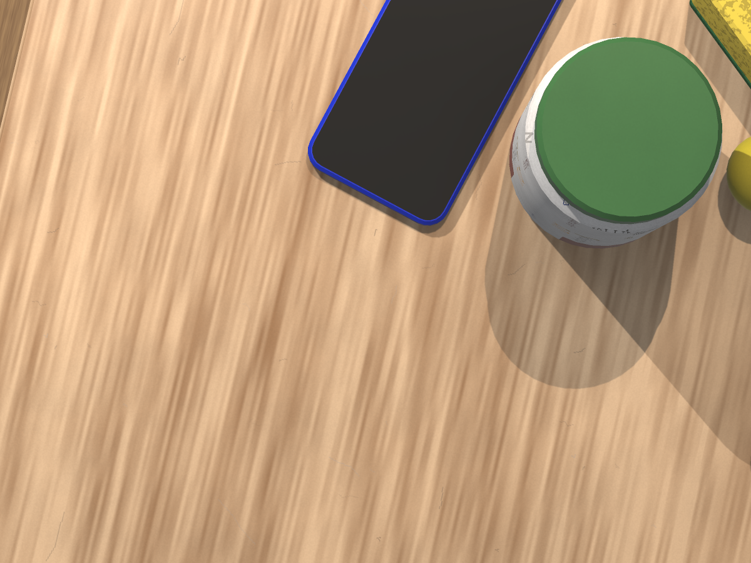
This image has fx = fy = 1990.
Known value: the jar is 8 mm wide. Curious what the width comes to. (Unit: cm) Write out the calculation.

8 mm can't be right, so I'll go by the picture.
Distance from the camera ≈ 80.0 cm
Edge pixels: (567, 54), (659, 227)
Size in the image = √((659 - 567)² + (227 - 54)²) = 196 px
Physical size = distance from the camera × size in the image / focal length = 80.0 × 196 / 1990 = 7.9 cm
